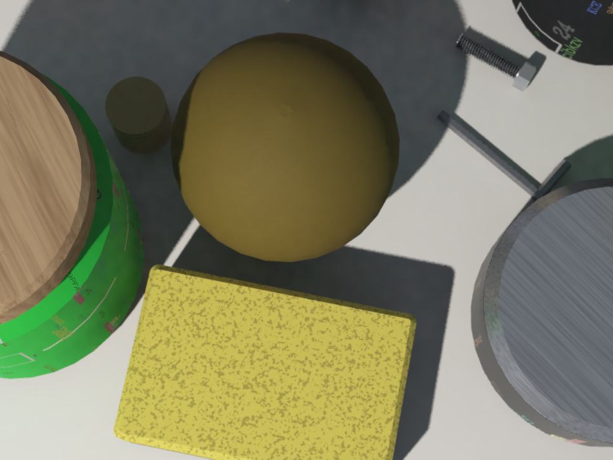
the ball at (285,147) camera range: 13.1 in.
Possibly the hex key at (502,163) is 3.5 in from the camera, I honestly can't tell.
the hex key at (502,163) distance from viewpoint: 15.9 in.
